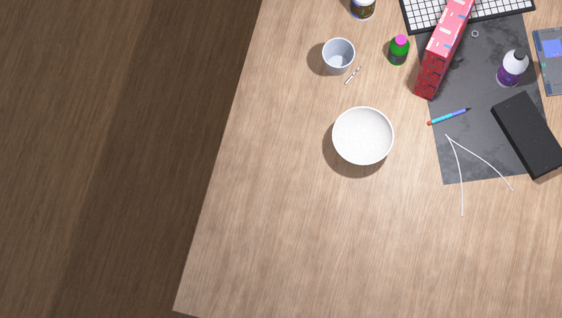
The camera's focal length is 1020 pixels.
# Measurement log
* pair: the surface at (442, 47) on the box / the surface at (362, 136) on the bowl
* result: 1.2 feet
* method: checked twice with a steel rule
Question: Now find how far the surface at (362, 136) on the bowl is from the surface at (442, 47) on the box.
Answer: 1.2 feet

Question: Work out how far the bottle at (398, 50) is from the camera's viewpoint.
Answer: 8.8 feet

